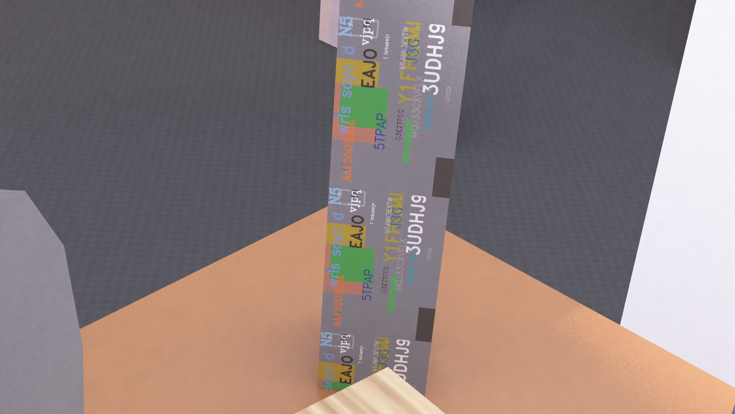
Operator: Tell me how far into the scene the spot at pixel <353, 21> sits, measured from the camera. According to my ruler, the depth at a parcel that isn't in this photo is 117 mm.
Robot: 344 mm.
